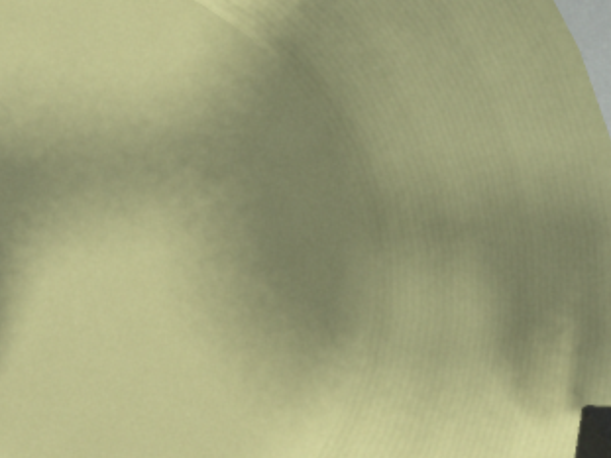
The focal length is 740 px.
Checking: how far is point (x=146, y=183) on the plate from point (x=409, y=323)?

2 inches

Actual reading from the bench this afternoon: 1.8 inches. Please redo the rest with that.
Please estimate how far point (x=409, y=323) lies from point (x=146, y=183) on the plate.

1.8 inches

